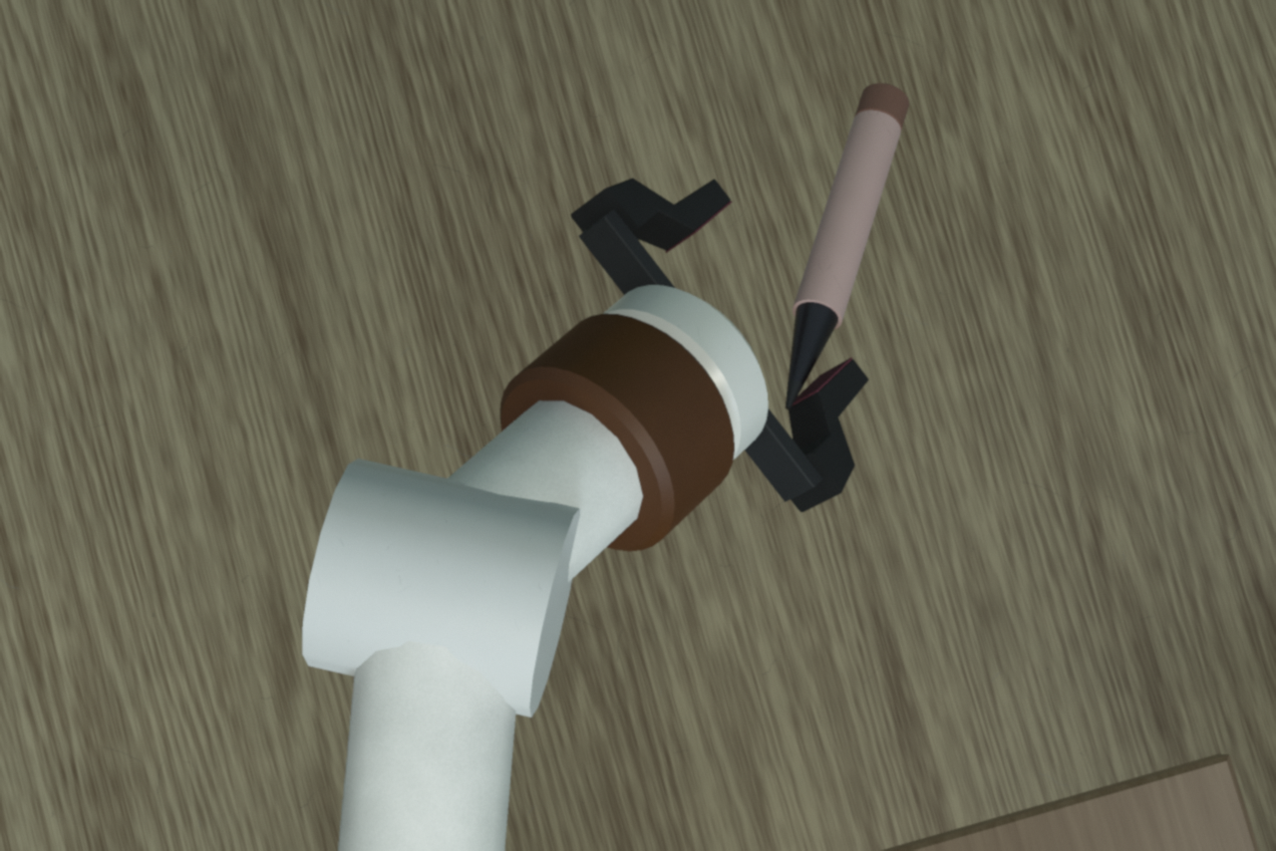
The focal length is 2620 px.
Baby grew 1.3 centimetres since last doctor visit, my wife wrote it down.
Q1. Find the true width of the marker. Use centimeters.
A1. approx. 1.8 centimetres

